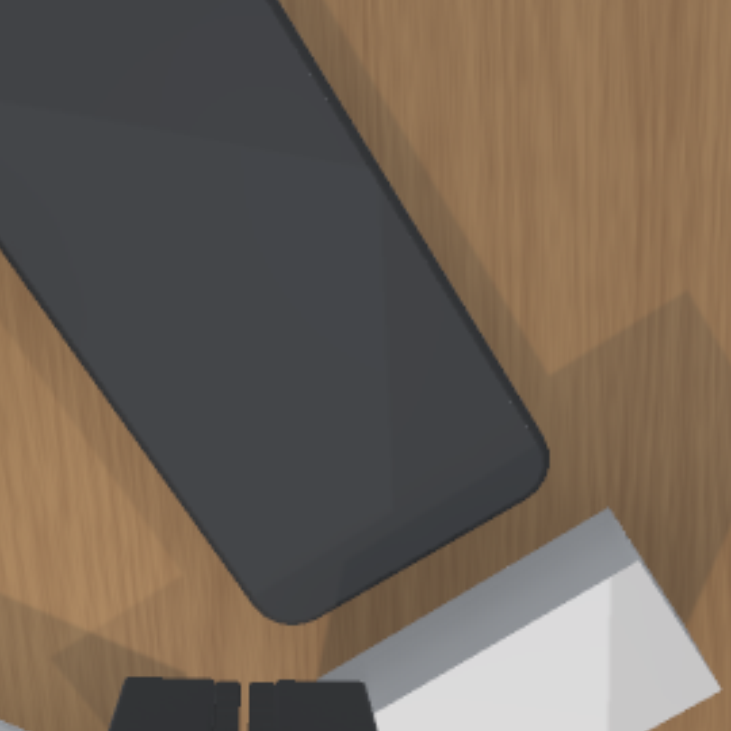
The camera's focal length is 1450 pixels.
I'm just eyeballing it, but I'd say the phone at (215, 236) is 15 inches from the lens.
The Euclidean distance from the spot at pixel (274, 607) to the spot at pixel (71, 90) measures 4.9 inches.
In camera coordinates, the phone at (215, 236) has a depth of 12.2 inches.
